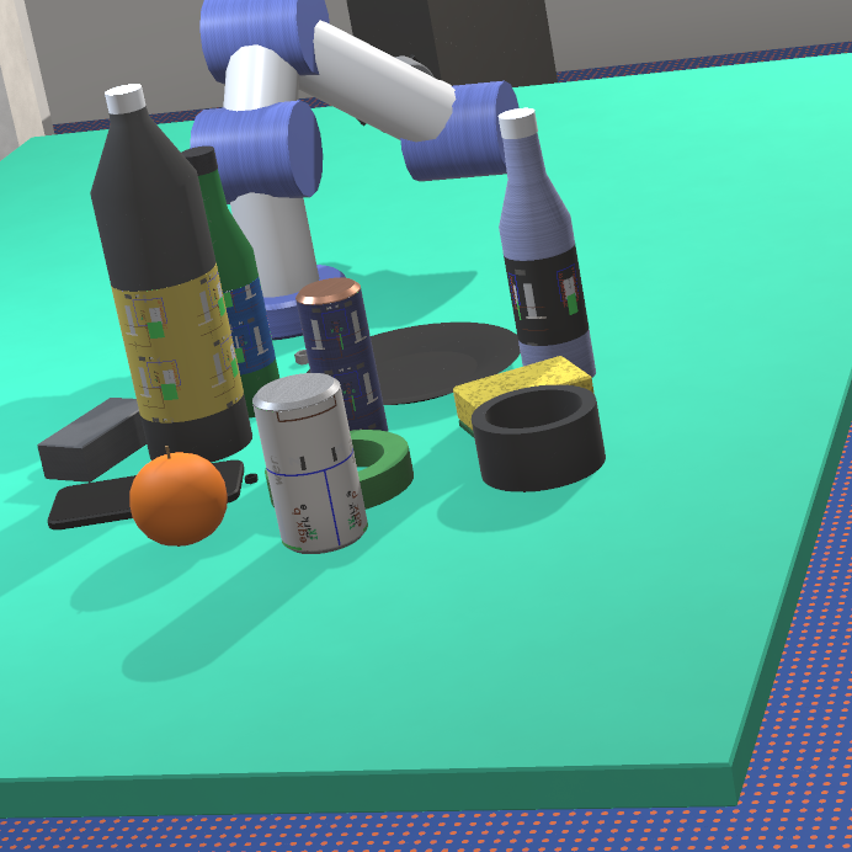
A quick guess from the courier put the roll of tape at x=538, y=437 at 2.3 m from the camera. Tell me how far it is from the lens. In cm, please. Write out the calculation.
True size ≈ 9.4 cm
Opposite edges: (477, 448), (599, 428)
Size in pixels = √((599 - 477)² + (448 - 428)²) = 124 px
Focal length ≈ 2670 px
Depth = focal length × true size / size in pixels = 2670 × 9.4 / 124 = 202.4 cm
